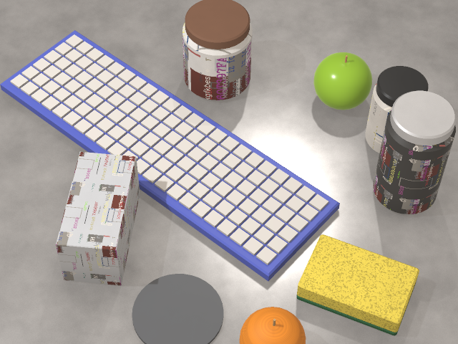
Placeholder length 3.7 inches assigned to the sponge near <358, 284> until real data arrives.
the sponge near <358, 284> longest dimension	4.4 inches
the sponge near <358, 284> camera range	40.2 inches
